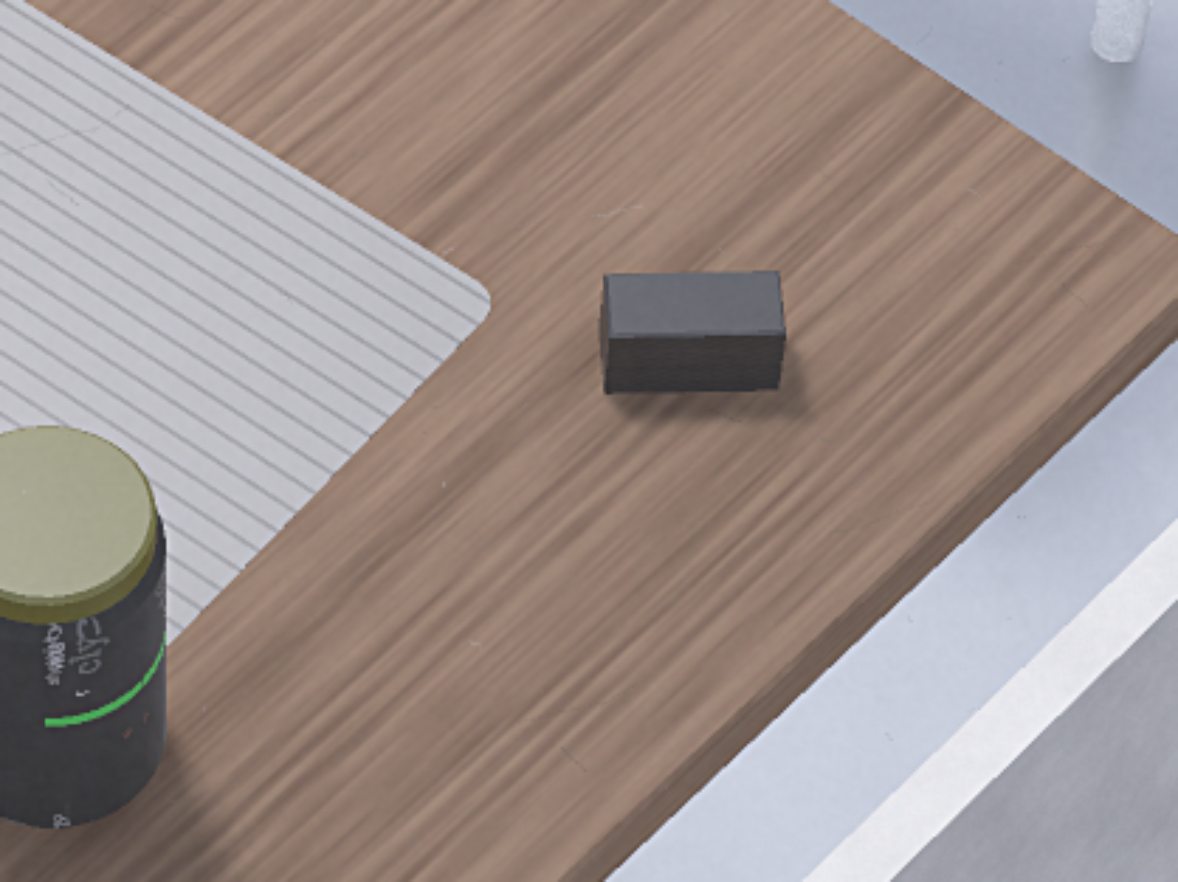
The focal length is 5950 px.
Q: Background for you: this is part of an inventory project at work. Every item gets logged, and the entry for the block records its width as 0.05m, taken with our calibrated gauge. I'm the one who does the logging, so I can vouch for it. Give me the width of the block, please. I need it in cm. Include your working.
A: Physical size ≈ 5.0 cm, as given
No estimate is needed, so the answer is 5.0 cm.
